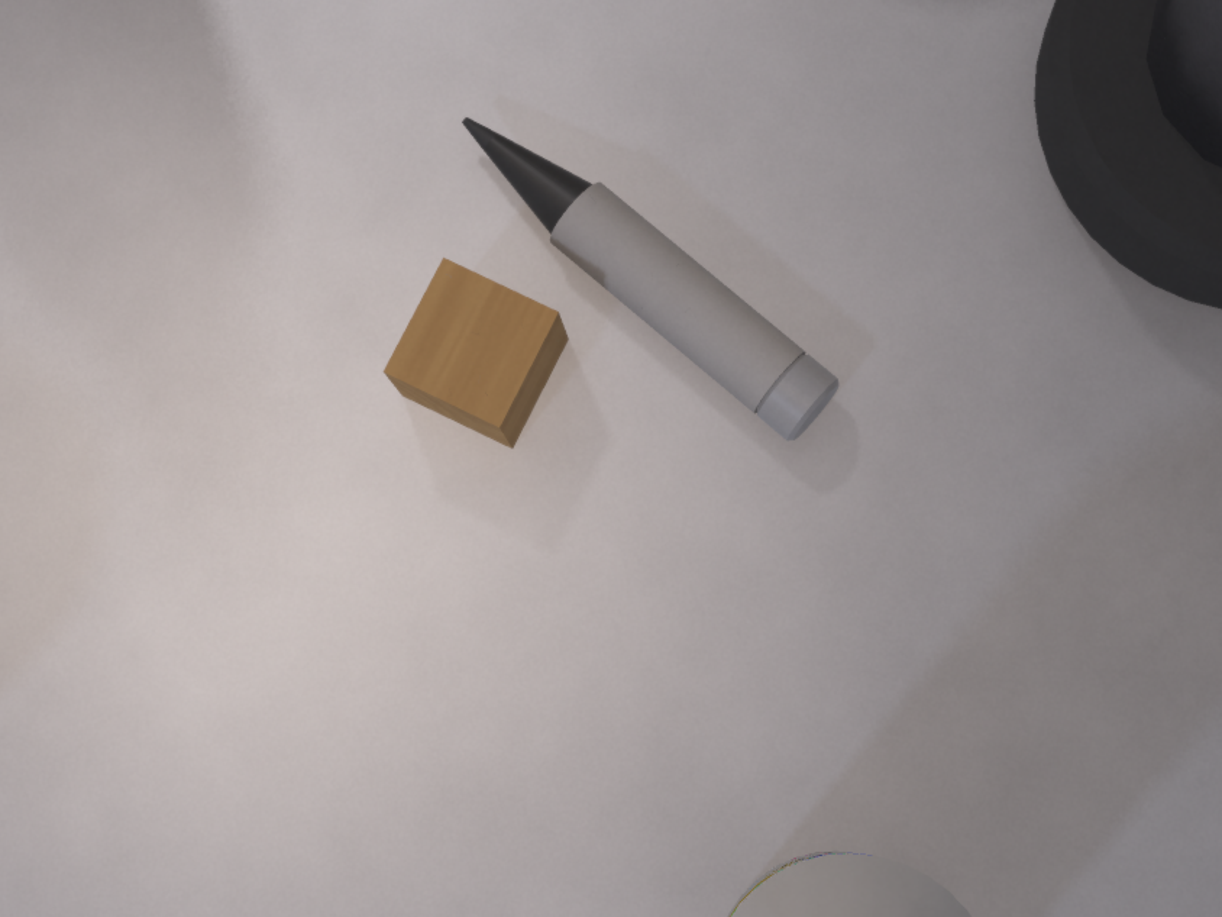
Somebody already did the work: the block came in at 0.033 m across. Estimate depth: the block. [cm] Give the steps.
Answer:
Physical span = 3.3 cm (given)
Edges: (411, 319), (543, 385)
Apparent span = √((543 − 411)² + (385 − 319)²) = 148 px
Focal length ≈ 2330 px
Distance = focal length × physical span ÷ apparent span = 2330 × 3.3 ÷ 148 = 52.0 cm
